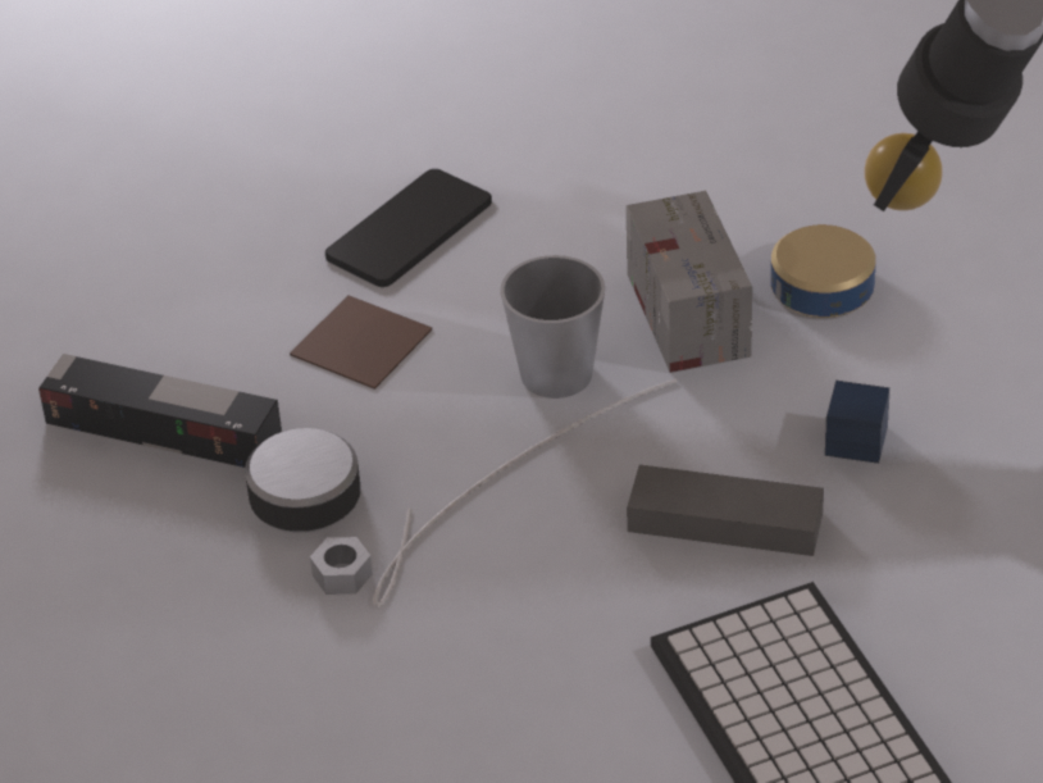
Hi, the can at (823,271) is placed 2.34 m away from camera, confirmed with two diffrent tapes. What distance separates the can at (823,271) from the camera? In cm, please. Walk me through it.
Depth = 234.0 cm (from the question)
So the depth is 234.0 cm.
